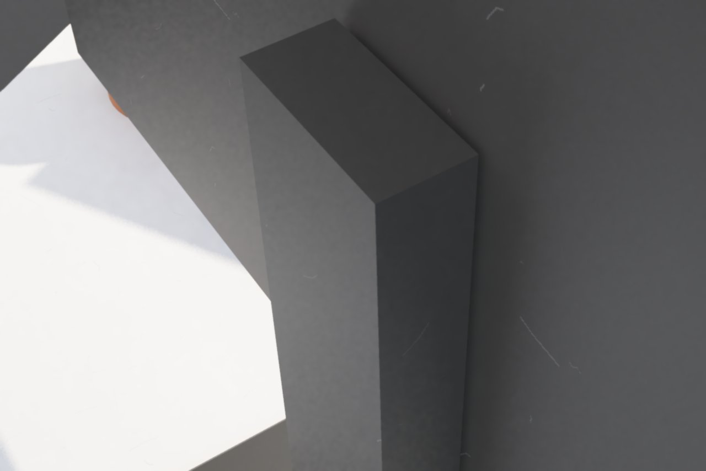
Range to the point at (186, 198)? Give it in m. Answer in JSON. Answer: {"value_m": 0.632}
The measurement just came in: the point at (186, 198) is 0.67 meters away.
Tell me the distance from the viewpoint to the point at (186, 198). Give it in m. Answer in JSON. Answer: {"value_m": 0.67}
